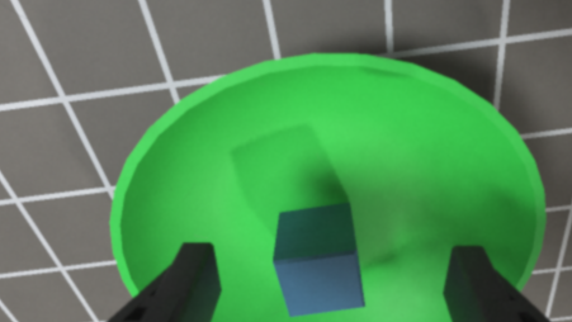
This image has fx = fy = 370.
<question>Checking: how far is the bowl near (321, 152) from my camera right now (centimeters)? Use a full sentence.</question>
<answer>The range from the camera to the bowl near (321, 152) is 13.9 cm.</answer>
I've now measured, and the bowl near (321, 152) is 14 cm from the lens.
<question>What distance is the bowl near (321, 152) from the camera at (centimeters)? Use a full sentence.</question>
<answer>The bowl near (321, 152) sits 14 cm from the camera.</answer>
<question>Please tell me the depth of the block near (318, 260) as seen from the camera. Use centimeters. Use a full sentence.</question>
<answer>The block near (318, 260) sits 12.8 cm from the camera.</answer>
